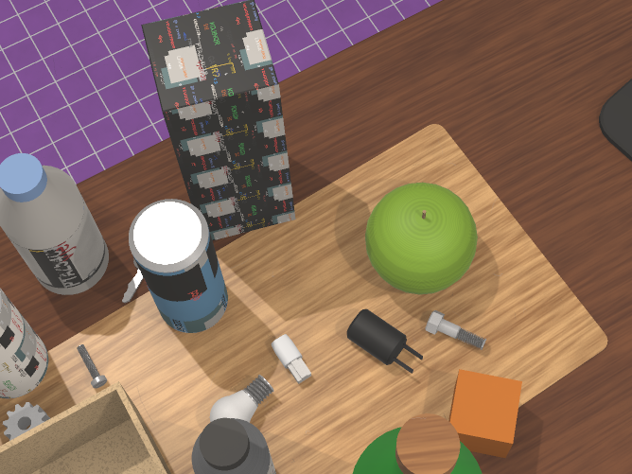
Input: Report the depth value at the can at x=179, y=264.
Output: 77.7 cm.
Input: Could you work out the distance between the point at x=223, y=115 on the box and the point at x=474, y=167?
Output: 26.6 cm.
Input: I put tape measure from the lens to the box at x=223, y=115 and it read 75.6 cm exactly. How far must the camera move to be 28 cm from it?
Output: 47.6 cm.
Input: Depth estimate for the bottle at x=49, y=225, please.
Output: 81.3 cm.
